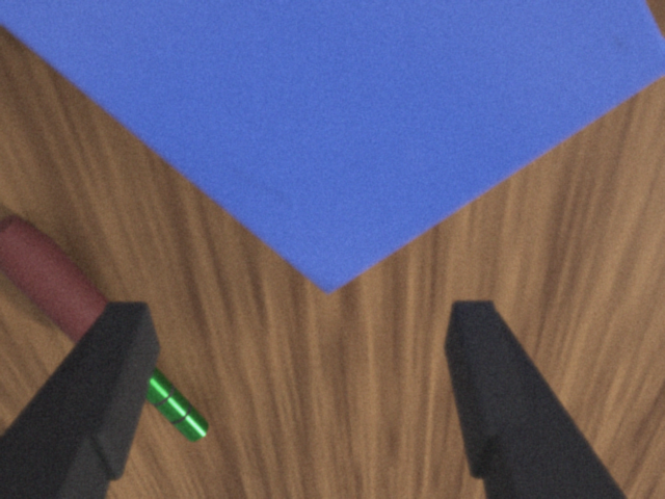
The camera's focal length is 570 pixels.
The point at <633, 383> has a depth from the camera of 14 centimetres.
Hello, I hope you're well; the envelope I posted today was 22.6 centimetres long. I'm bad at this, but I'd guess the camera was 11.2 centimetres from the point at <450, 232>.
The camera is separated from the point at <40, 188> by 10.3 centimetres.
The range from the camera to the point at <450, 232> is 11 centimetres.
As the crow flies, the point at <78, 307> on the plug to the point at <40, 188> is 2.3 centimetres.
